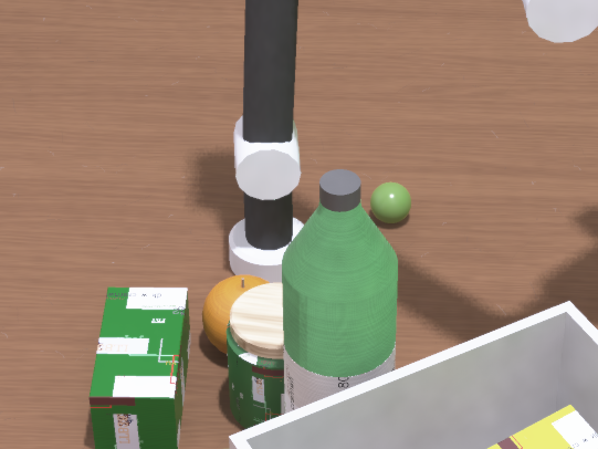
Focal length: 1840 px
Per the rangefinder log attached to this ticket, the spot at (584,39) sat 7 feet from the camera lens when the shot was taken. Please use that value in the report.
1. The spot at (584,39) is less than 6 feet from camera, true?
No.
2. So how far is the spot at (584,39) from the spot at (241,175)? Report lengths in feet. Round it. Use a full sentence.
A string stretched from the spot at (584,39) to the spot at (241,175) would measure 2 feet.
